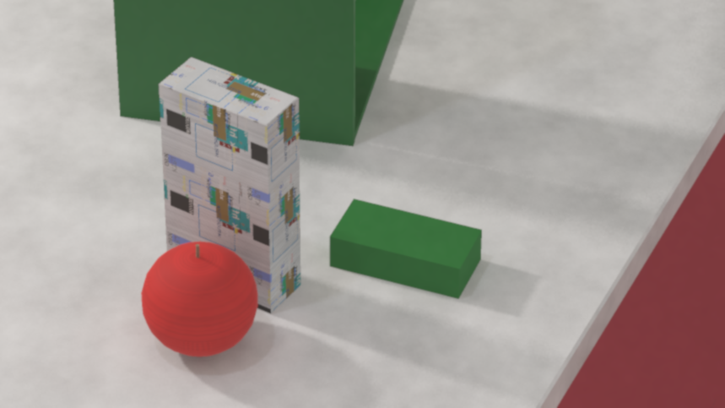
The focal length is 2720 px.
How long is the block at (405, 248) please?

Around 0.1m.

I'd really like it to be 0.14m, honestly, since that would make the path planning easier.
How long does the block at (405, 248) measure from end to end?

Around 0.1m.

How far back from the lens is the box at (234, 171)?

Around 1.82m.

